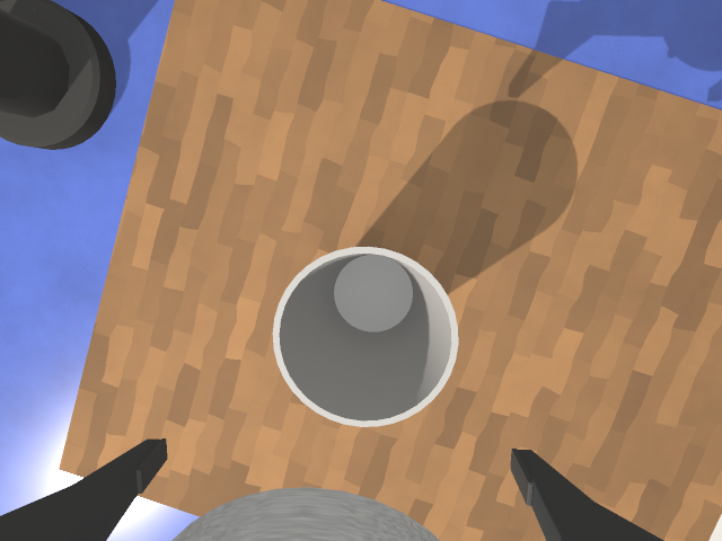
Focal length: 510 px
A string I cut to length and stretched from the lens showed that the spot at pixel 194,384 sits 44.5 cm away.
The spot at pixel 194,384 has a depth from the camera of 44.5 cm.
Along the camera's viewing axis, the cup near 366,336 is 41.3 cm out.
